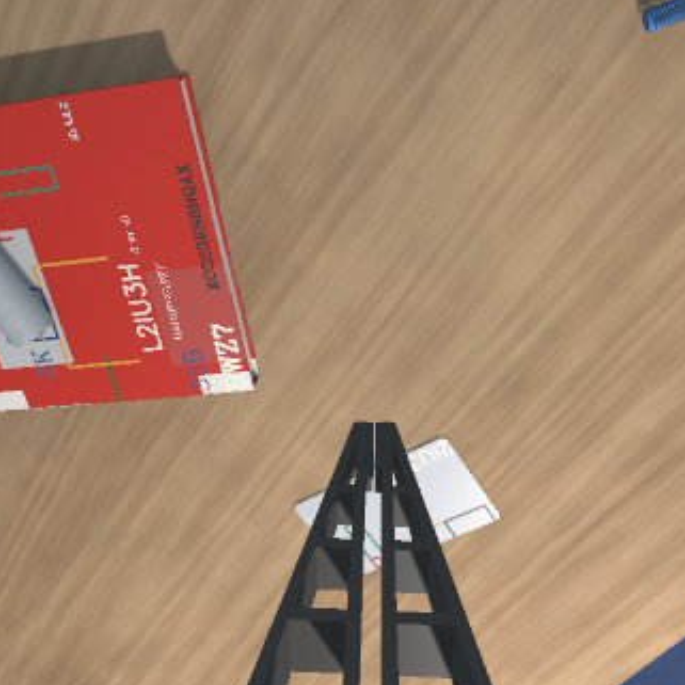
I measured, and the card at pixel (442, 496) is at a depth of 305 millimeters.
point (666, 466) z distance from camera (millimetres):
284
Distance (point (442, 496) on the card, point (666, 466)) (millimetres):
101
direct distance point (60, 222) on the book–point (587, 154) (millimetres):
206
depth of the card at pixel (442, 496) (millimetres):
305
